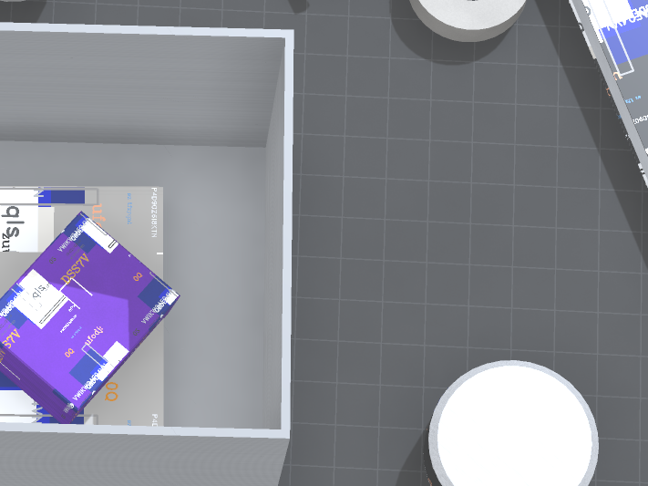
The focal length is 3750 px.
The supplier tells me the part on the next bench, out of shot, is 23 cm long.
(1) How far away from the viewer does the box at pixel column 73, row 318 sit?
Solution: 187 cm
